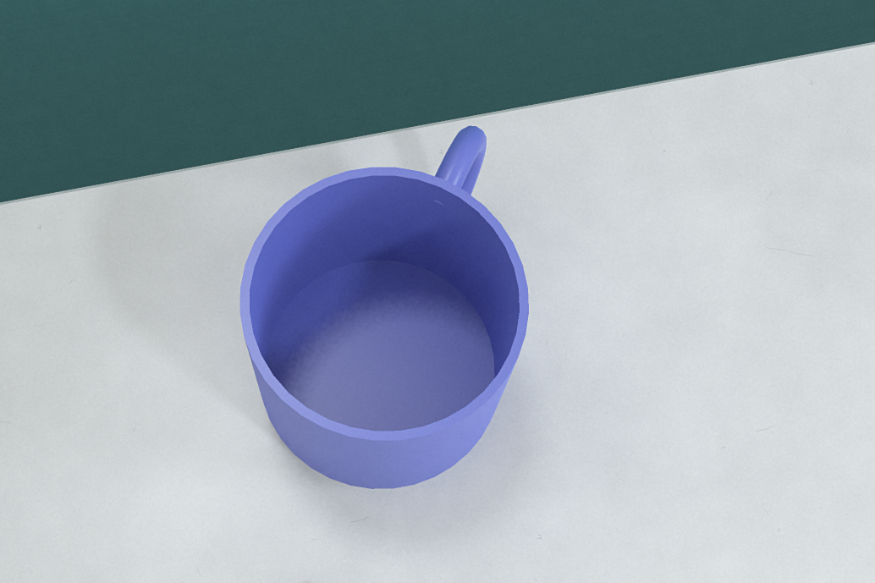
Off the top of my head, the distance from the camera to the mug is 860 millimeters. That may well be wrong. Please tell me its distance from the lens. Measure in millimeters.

The camera is 482 millimeters from the mug.

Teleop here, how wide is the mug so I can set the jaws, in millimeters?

I'd say 91 millimeters.

